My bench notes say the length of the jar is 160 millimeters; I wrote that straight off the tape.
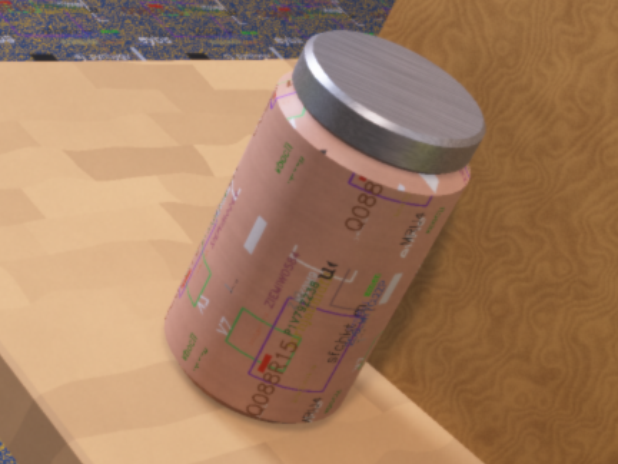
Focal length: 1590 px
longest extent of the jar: 160 millimeters
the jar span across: 81 millimeters
